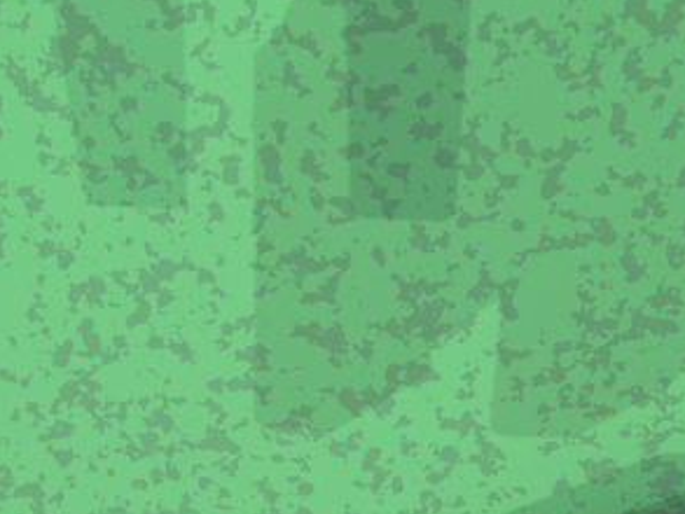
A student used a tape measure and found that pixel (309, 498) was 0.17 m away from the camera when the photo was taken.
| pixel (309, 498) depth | 0.17 m. |
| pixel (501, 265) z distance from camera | 0.16 m. |
